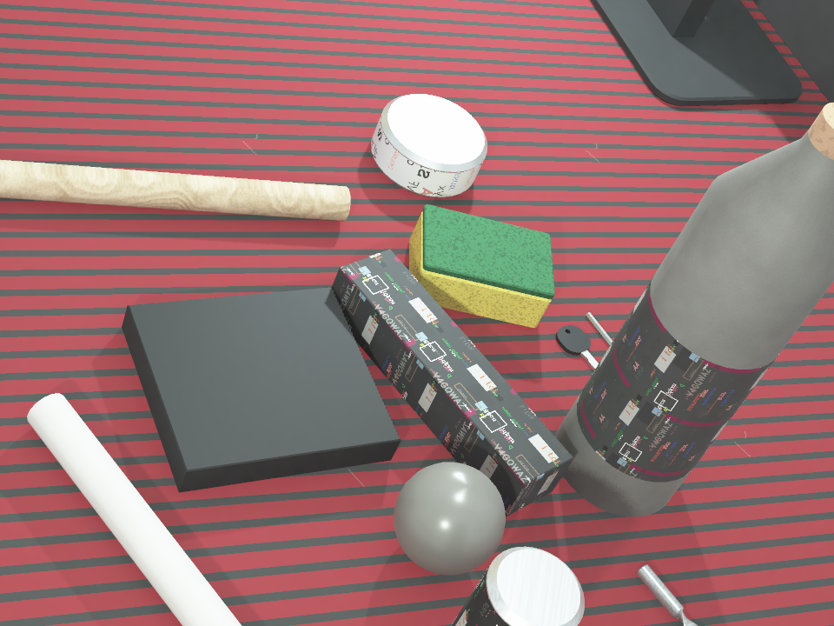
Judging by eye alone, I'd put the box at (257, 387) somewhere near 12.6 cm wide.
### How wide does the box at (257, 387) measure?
approximately 14.4 cm

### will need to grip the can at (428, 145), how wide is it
approximately 8.4 cm

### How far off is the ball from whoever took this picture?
approximately 86.8 cm

